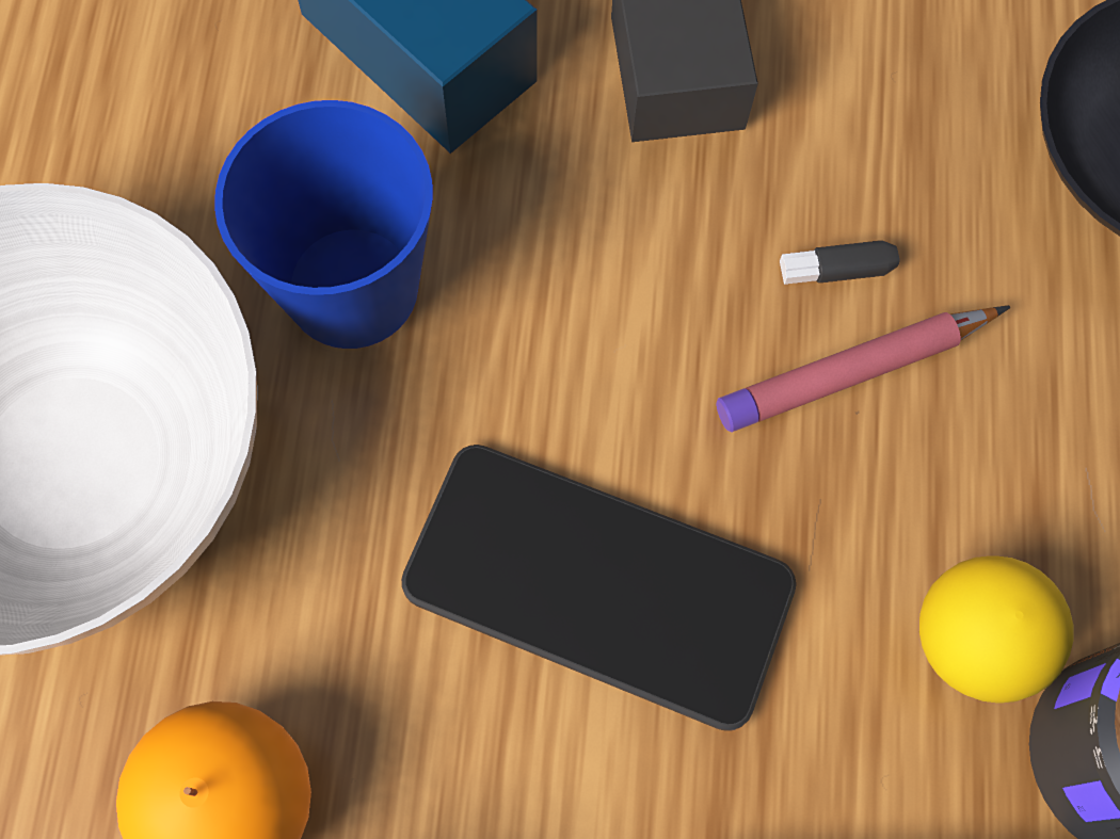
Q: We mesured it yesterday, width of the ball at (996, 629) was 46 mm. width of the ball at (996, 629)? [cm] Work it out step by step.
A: Actual span = 4.6 cm, as given
There's nothing to calculate: the width is 4.6 cm.
